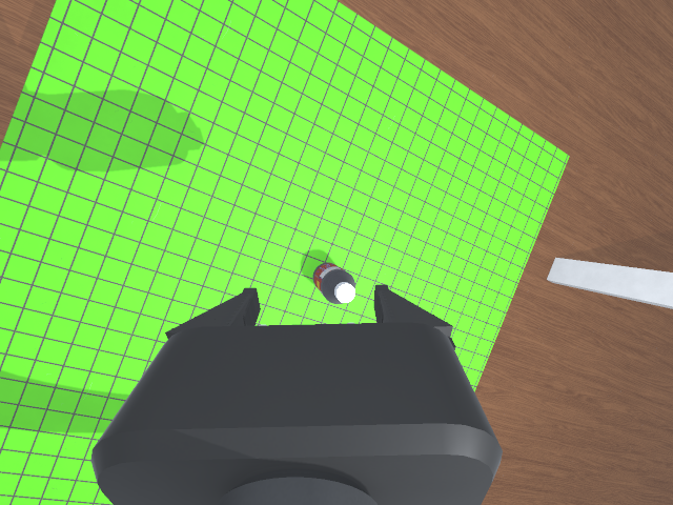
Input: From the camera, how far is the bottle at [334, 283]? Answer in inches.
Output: 17.4 inches
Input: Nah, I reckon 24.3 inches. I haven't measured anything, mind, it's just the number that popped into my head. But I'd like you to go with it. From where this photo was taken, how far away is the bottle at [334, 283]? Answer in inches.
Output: 17.4 inches
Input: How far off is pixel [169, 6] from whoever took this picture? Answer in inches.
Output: 17.2 inches
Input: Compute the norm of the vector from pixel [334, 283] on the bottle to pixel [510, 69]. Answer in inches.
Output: 62.5 inches
